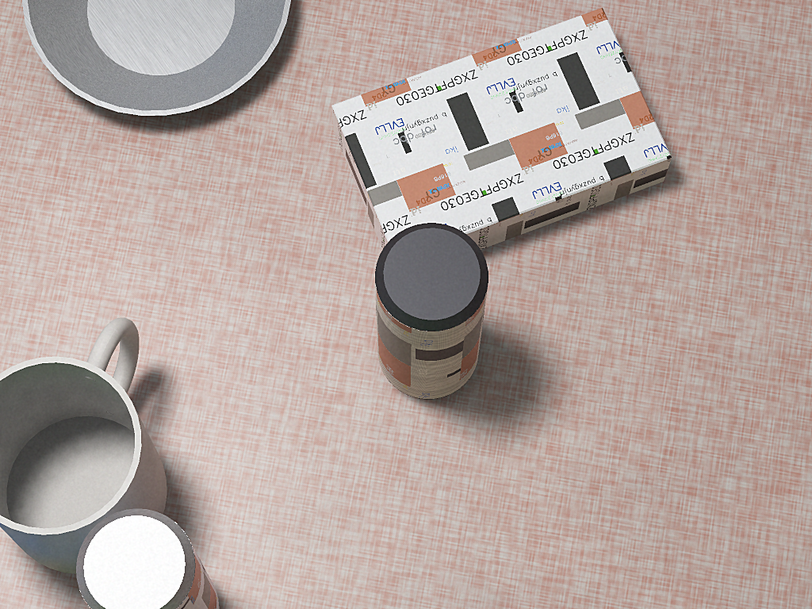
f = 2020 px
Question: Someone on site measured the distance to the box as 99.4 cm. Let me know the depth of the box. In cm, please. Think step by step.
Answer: Distance ≈ 99.4 cm (your figure)
So the depth is 99.4 cm.
